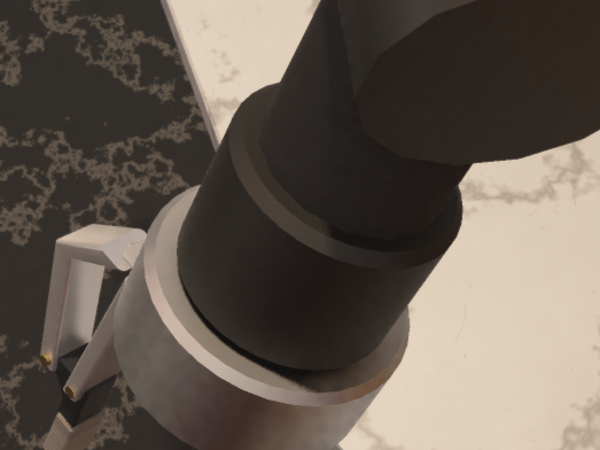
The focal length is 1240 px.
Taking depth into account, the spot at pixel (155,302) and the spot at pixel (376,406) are 0.42 m apart.
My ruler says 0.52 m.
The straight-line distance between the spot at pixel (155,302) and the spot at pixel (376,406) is 0.52 m.
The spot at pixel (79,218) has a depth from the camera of 1.96 m.
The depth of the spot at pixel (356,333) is 0.4 m.
